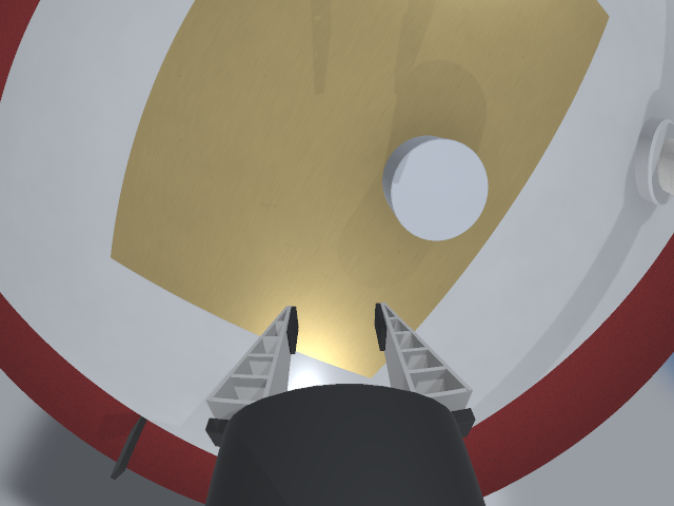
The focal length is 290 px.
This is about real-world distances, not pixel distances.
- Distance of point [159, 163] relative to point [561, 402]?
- 287 cm
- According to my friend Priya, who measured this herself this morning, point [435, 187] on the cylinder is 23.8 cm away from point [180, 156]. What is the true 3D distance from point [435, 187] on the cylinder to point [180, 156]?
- 23.8 cm
